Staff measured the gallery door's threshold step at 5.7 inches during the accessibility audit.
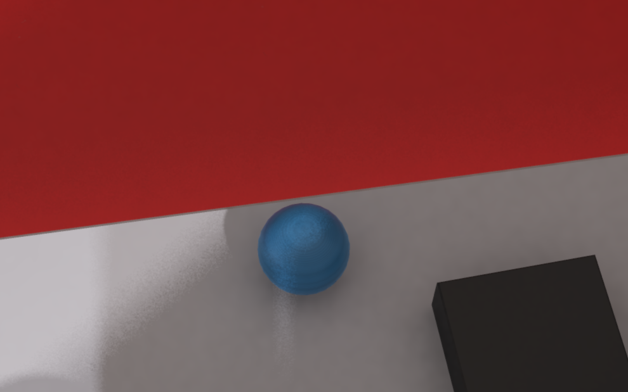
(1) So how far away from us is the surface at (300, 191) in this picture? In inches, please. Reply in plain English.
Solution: 52.3 inches from the camera.
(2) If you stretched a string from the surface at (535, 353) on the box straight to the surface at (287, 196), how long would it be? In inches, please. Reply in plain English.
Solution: 30.1 inches
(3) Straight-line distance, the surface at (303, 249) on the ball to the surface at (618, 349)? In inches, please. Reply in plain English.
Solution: 5.4 inches or so.
